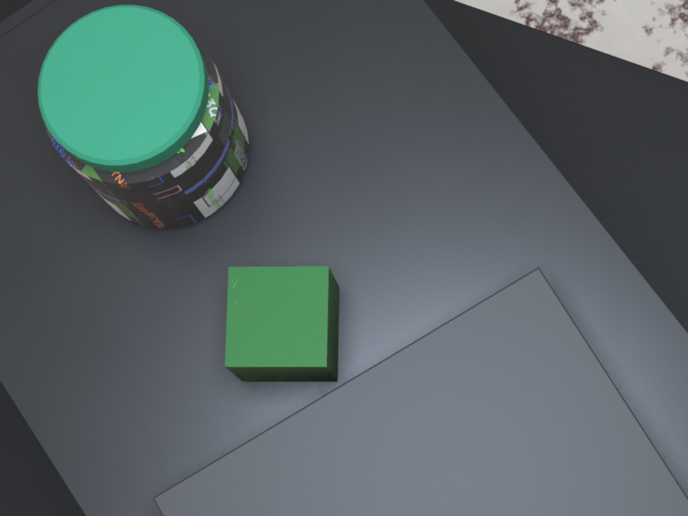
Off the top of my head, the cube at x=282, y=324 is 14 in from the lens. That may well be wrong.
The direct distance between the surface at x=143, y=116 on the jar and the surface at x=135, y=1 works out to 6 in.
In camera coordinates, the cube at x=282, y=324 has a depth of 27 in.
